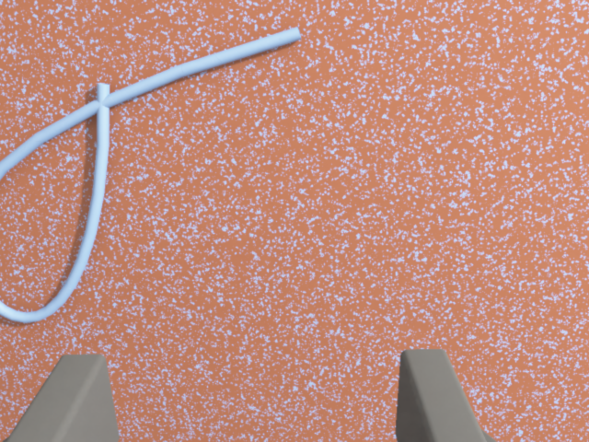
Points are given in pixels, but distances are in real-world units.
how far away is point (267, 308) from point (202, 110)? about 3.9 inches
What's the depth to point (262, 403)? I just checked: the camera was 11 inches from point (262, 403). 11 inches
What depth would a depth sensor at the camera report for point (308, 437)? about 11.2 inches
